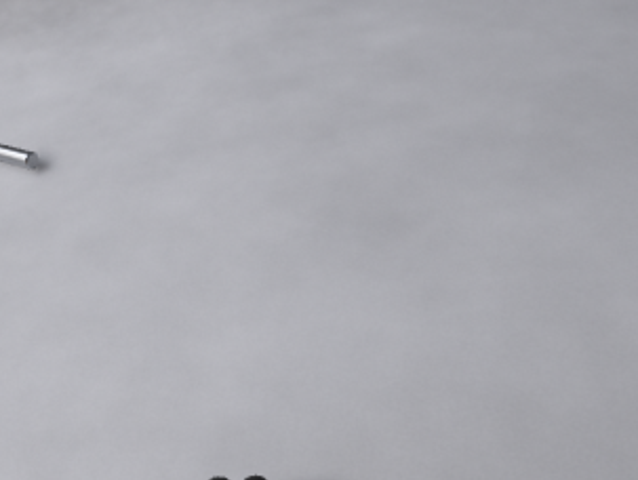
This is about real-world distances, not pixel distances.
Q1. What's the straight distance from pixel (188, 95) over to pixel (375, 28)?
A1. roughly 9.2 cm

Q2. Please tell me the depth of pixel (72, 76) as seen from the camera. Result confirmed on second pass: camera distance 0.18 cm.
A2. That 0.18 cm doesn't fit this picture. I'd estimate 33.3 cm.

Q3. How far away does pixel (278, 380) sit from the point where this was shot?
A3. roughly 18.3 cm

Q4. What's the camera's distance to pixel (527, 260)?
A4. roughly 20.5 cm

